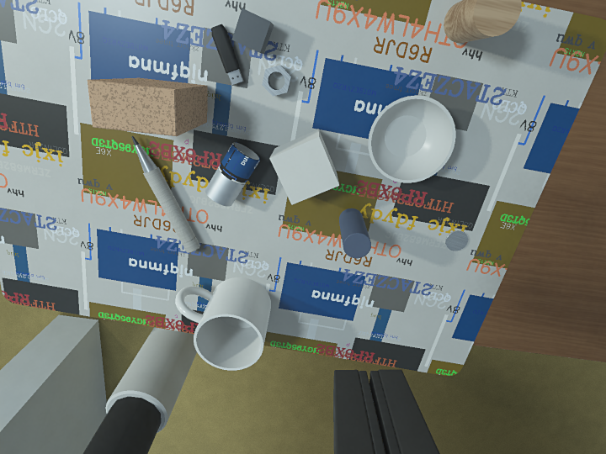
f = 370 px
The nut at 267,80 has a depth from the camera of 36.3cm.
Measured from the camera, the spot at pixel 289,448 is 162.9cm away.
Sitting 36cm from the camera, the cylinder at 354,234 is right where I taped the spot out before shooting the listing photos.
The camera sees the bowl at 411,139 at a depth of 39cm.
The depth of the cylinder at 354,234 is 36cm.
